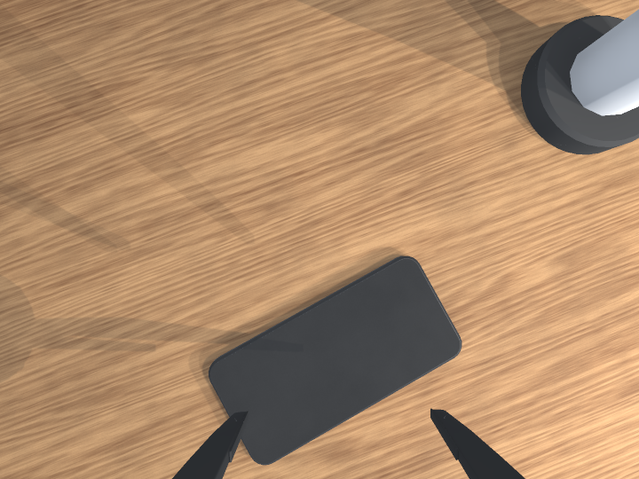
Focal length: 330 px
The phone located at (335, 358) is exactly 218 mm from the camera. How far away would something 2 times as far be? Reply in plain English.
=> Going by the figure you gave, it's 436 mm.
